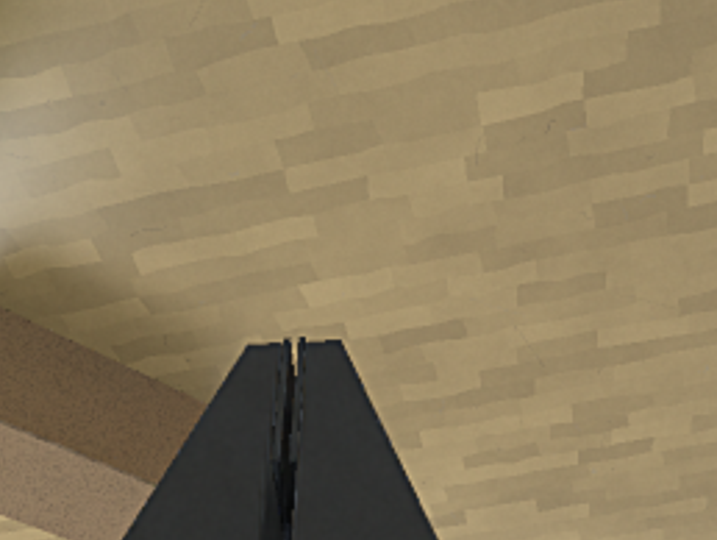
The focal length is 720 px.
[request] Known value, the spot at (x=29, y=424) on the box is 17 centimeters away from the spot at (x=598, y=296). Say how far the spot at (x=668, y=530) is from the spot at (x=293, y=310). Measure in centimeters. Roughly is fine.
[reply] 19 centimeters
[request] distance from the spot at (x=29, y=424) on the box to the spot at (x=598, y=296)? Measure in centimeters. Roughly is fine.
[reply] 17 centimeters
